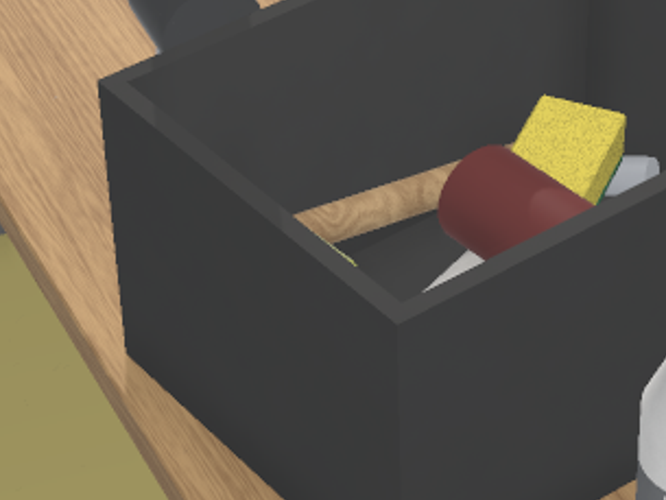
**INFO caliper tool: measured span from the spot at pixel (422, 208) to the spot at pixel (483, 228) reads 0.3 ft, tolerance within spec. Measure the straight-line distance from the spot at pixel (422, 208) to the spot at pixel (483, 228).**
0.3 ft.

